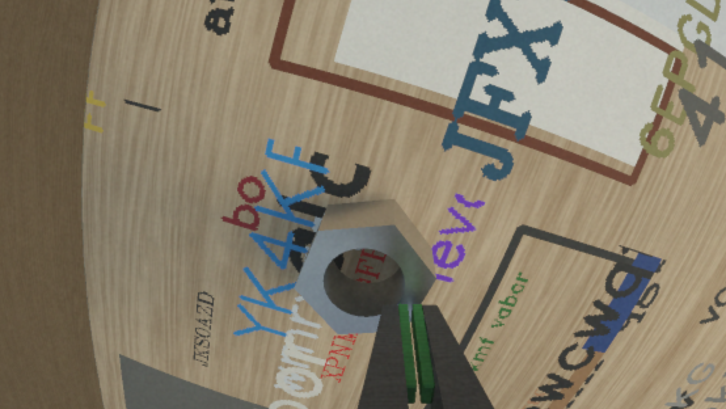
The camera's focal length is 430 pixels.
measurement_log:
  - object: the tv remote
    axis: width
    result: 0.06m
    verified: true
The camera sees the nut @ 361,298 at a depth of 0.12m.
